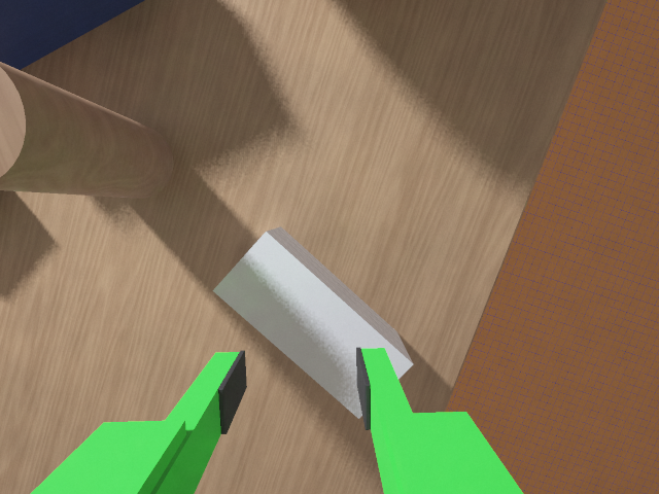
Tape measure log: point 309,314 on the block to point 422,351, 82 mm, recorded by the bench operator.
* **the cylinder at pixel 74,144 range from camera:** 117 mm
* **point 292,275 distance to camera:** 151 mm
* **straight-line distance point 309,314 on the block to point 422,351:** 82 mm
